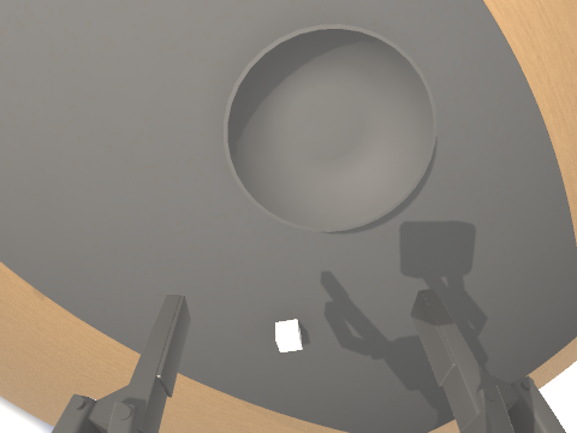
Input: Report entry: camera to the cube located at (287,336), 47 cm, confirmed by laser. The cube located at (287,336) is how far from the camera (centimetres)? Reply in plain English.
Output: It's 47 cm.
